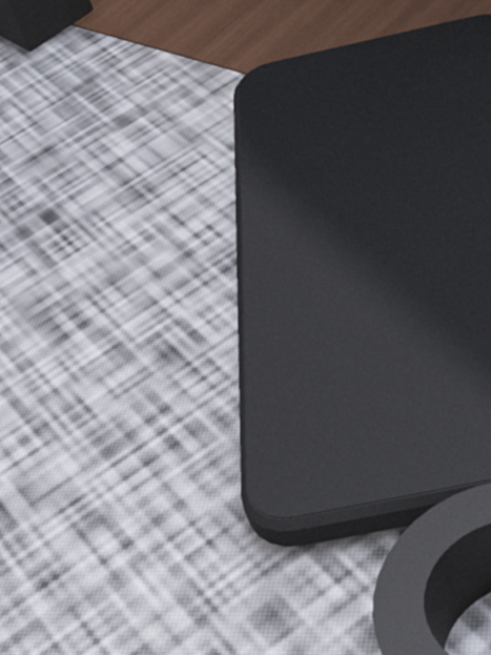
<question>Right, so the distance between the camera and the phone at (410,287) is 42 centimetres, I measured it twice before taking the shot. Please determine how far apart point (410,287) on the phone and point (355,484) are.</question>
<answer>About 6.8 centimetres.</answer>
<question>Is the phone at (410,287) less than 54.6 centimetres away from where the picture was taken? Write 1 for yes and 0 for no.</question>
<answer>1</answer>
